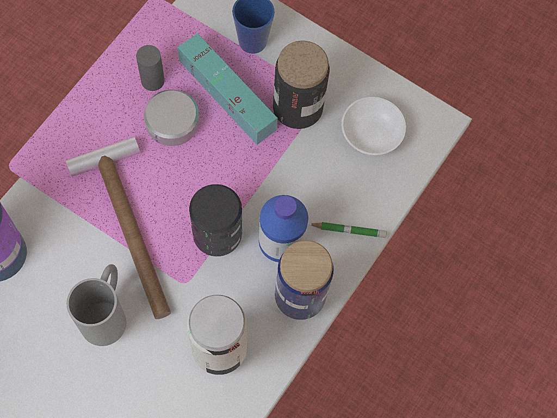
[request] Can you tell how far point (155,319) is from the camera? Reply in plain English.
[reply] I'd estimate 1.37 m.
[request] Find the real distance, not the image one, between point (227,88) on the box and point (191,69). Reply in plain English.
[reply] Approximately 0.08 m.
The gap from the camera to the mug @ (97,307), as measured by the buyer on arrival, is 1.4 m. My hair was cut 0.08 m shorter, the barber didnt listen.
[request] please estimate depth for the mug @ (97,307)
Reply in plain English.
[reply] No need to estimate: it's 1.4 m.
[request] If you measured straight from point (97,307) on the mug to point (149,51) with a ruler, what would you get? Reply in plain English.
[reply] I get 0.4 m.
